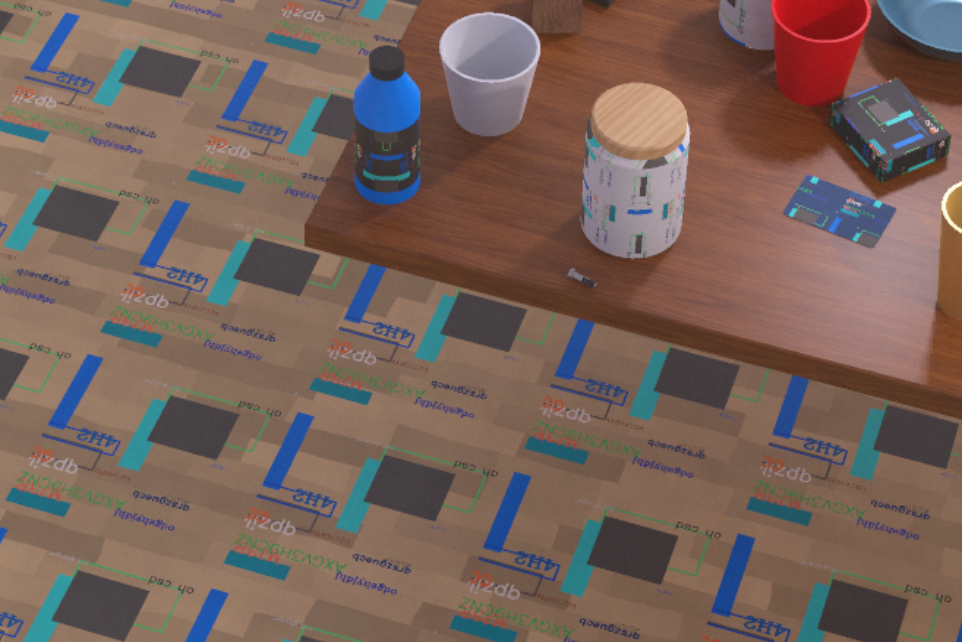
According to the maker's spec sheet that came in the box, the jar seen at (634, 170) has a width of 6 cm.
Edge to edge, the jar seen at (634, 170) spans 6 cm.
